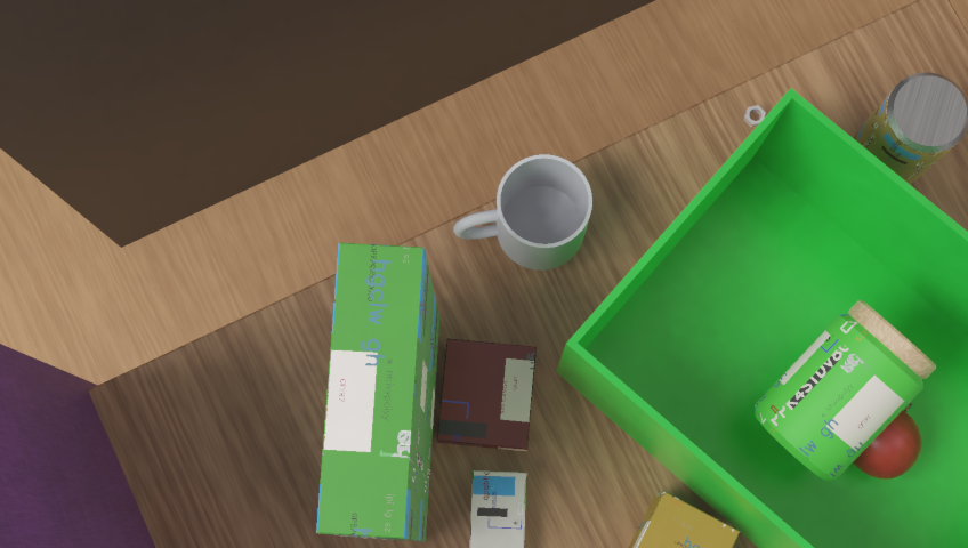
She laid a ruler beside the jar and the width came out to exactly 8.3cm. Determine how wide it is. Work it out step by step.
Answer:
Actual span ≈ 8.3 cm (as stated)
So the width is 8.3 cm.
